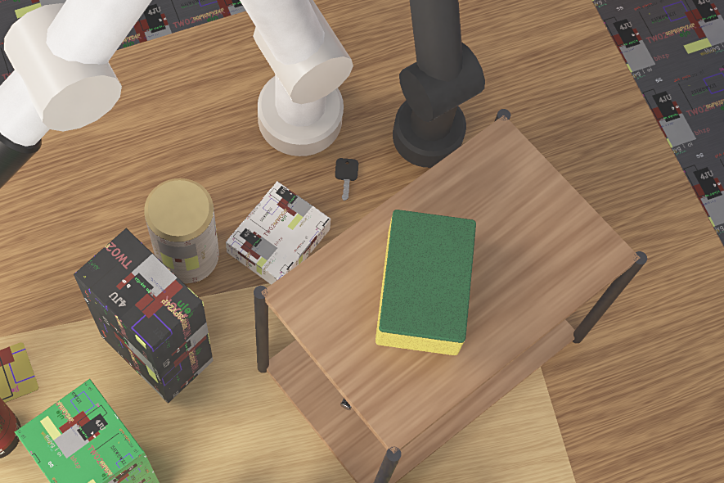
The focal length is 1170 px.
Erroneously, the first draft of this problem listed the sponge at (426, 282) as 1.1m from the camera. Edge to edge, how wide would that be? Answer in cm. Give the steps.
Distance from the camera ≈ 93.1 cm
Opposite edges: (382, 277), (469, 287)
Size in the image = √((469 - 382)² + (287 - 277)²) = 88 px
Actual size = distance from the camera · size in the image / focal length = 93.1 · 88 / 1170 = 7.0 cm
